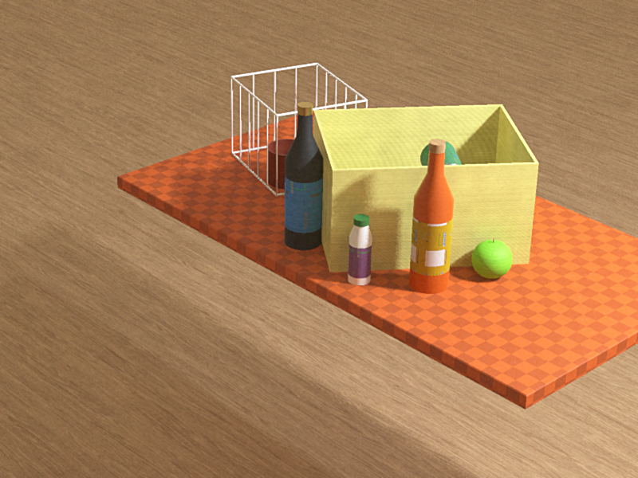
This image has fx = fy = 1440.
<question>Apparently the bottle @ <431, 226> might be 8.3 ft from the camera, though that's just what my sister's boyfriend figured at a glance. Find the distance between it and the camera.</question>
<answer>Around 8.9 ft</answer>
